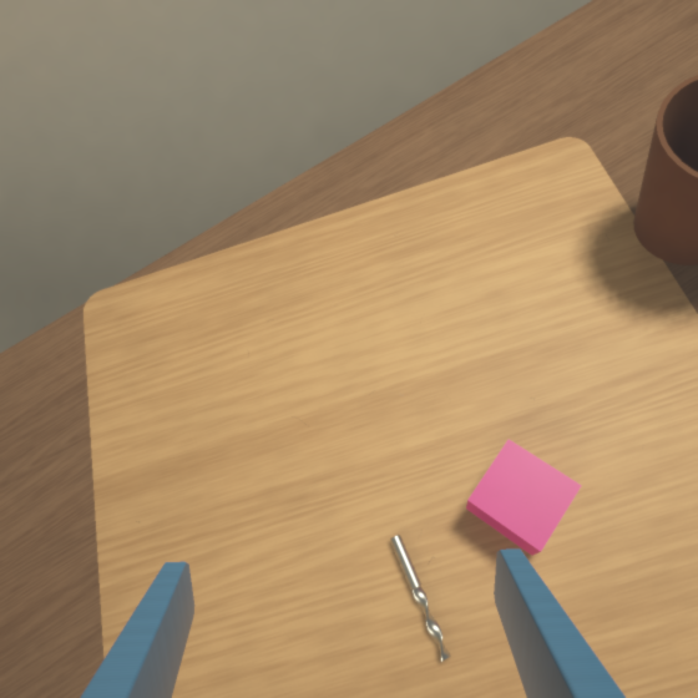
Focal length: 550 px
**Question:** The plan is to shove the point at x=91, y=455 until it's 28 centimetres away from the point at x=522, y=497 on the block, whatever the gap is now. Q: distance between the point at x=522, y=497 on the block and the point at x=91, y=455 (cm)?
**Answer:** about 27.8 centimetres

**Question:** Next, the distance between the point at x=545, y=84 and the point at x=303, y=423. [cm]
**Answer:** about 33 centimetres

